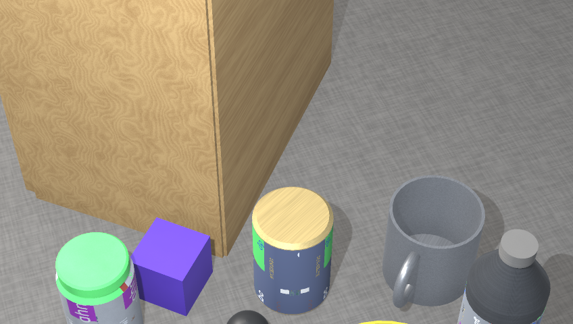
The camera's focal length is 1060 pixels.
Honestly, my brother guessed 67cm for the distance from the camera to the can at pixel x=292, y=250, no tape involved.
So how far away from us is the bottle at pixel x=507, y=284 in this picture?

86.2cm

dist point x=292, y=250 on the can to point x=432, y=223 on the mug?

19.2cm

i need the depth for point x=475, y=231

101.2cm

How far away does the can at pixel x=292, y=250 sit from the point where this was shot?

93.3cm

